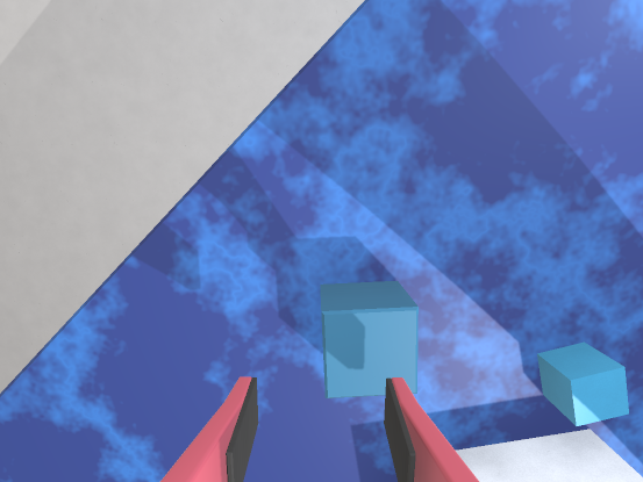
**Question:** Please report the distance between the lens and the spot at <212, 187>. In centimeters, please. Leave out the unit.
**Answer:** 20.1

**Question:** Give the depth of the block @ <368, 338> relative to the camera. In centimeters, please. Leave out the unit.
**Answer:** 16.9

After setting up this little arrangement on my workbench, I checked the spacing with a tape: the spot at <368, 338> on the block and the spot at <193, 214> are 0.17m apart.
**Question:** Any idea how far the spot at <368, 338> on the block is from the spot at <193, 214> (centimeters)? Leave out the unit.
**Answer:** 17

